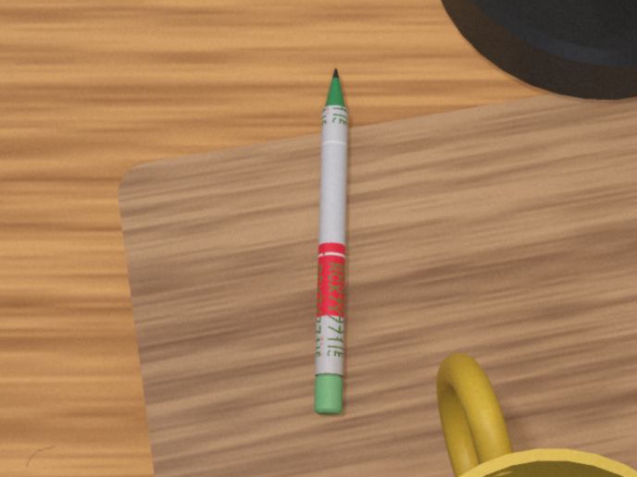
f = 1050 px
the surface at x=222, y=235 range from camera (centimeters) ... 39.4
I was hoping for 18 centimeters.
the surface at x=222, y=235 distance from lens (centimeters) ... 39.4
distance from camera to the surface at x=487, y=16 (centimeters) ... 38.6
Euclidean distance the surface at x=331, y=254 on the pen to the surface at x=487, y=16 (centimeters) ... 10.5
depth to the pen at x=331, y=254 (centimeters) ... 38
